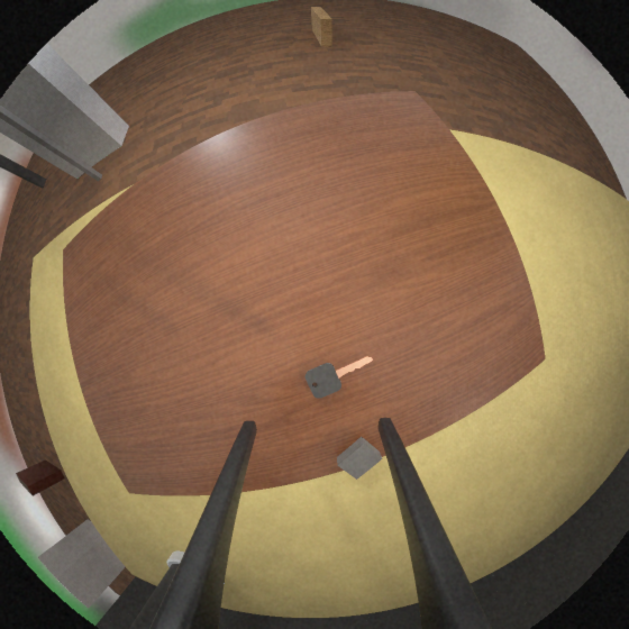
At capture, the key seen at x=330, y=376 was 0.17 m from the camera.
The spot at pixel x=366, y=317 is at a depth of 0.17 m.
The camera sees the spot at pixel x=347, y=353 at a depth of 0.17 m.
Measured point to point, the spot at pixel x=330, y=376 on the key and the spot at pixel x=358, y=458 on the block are 0.07 m apart.
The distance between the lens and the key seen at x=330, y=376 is 0.17 m.
